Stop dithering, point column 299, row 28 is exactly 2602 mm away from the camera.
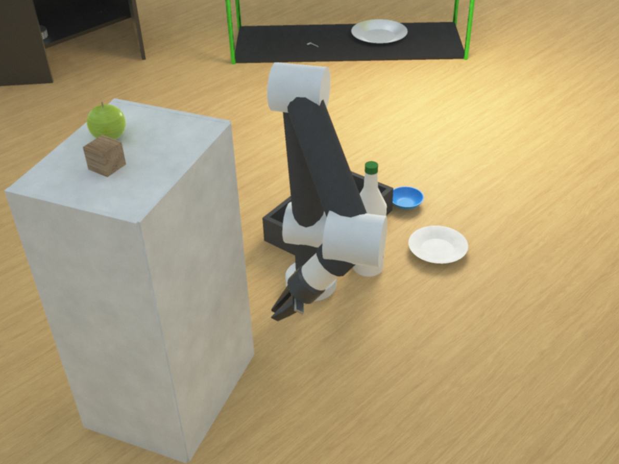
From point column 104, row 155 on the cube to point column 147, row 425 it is 482 mm.
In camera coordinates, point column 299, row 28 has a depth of 2602 mm.
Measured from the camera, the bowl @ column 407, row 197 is 1855 mm away.
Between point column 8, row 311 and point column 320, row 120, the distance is 803 mm.
